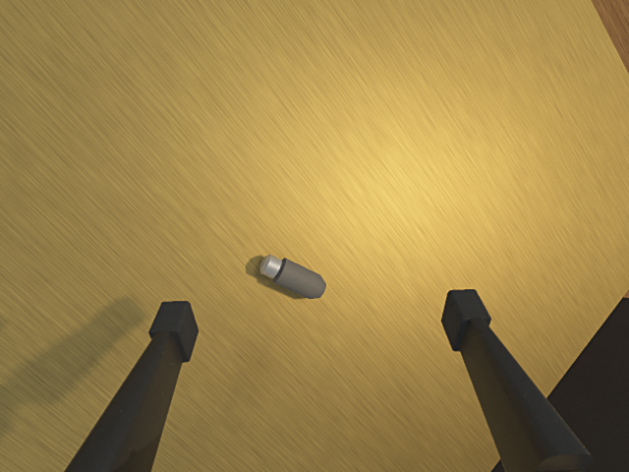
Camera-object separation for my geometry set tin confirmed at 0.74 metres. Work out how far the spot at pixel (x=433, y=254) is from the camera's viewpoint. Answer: Roughly 0.339 metres.
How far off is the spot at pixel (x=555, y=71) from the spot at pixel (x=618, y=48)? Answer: Around 1.708 metres, point to point.
